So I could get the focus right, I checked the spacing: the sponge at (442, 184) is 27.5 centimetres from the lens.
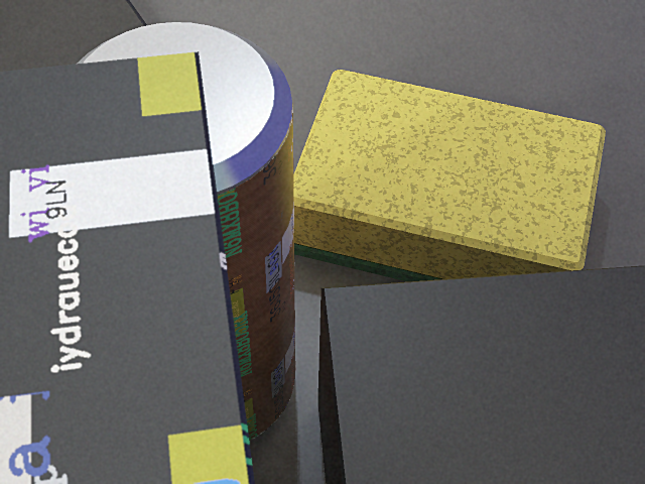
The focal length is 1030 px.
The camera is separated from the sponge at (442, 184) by 27.5 centimetres.
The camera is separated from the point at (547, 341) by 21.3 centimetres.
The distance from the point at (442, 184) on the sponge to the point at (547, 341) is 7.3 centimetres.
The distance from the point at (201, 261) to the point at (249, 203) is 6.4 centimetres.
